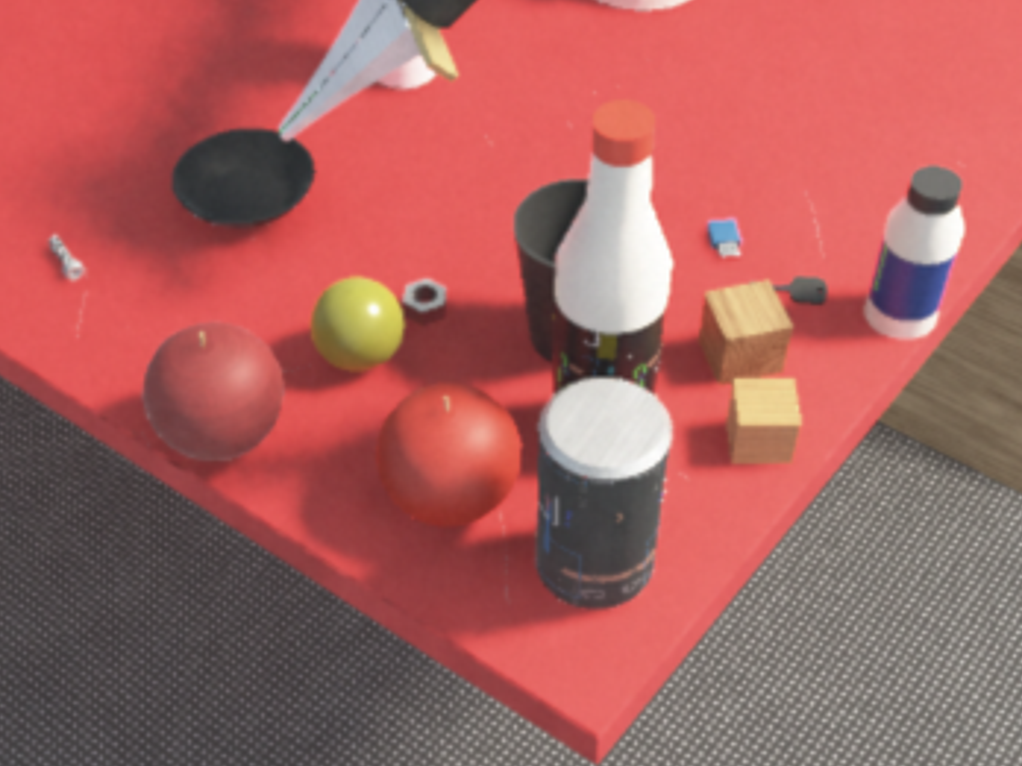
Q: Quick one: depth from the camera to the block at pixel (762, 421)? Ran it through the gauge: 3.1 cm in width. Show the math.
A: Physical span = 3.1 cm (as stated)
Edges: (726, 421), (800, 421)
Apparent span = 800 − 726 = 74 px
Focal length ≈ 1590 px
Distance = focal length × physical span / apparent span = 1590 × 3.1 / 74 = 66.6 cm
